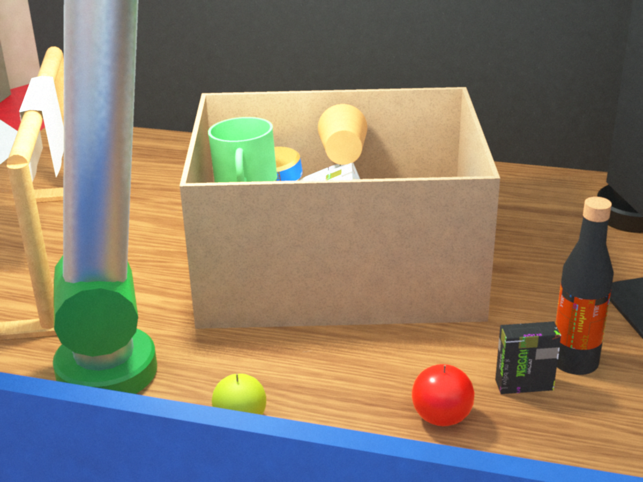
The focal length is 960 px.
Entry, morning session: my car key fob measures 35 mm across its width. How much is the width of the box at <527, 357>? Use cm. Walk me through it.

Depth: about 116.5 cm
Edges: (497, 359), (558, 355)
Span in pixels = sqrt((558 - 497)^2 + (359 - 355)^2) = 61 px
Actual span = depth * span in pixels / focal length = 116.5 * 61 / 960 = 7.4 cm
